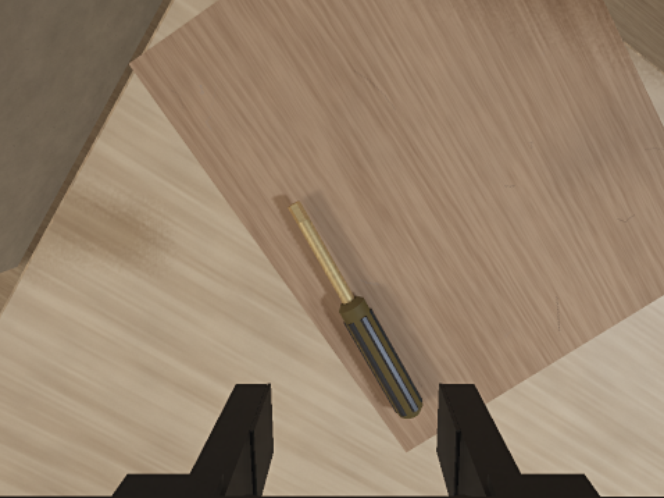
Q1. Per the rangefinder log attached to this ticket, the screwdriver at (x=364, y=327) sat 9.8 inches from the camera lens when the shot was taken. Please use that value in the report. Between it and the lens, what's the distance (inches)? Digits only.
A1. 9.8

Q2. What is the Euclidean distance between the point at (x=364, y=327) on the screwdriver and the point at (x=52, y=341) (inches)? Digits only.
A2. 6.8

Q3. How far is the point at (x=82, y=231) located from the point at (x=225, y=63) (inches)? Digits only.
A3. 4.6

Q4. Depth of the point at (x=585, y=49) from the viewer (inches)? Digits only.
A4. 9.4

